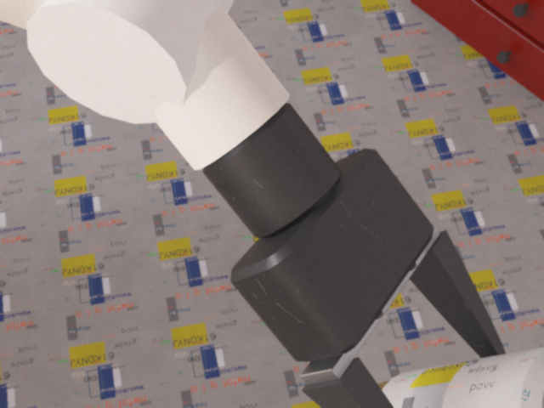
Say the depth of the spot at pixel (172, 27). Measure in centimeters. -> 33.1
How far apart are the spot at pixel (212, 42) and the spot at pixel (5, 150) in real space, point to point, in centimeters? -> 148.1
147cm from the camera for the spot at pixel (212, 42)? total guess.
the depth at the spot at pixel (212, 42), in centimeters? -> 35
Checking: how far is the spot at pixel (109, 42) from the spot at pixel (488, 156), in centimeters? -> 149.6
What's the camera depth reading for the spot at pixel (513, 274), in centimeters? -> 159.9
